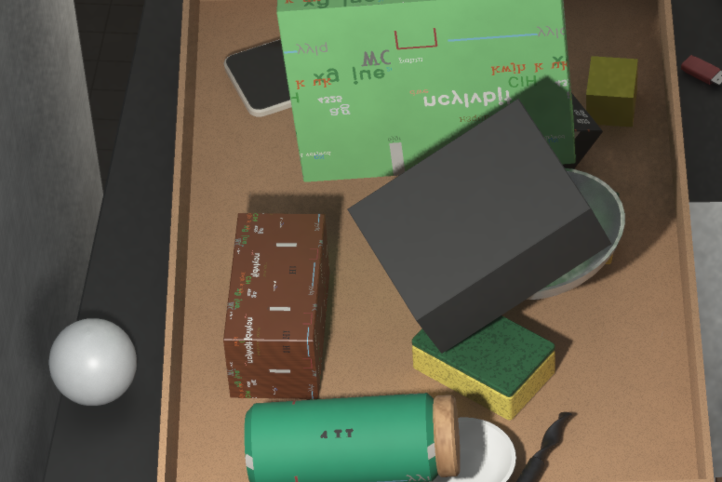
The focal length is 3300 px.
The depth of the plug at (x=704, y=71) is 273 cm.
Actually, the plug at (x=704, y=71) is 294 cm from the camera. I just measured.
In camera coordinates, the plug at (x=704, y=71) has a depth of 294 cm.
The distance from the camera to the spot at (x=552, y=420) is 268 cm.
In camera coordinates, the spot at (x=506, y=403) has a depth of 267 cm.
